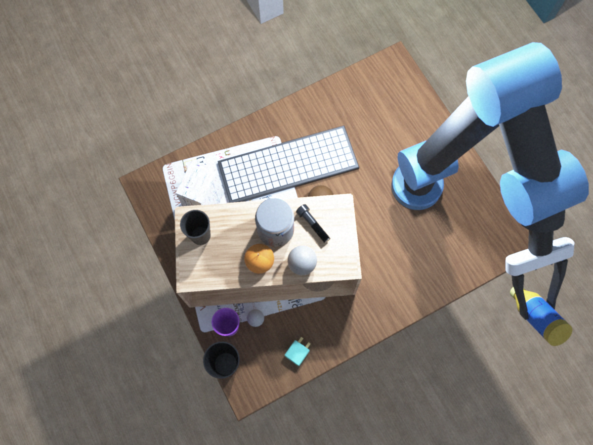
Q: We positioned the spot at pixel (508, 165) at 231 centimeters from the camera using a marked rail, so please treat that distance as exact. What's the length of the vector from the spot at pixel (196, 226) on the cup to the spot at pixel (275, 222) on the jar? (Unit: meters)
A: 0.18 m
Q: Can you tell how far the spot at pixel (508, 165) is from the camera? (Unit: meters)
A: 2.31 m
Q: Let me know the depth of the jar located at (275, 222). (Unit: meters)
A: 1.18 m
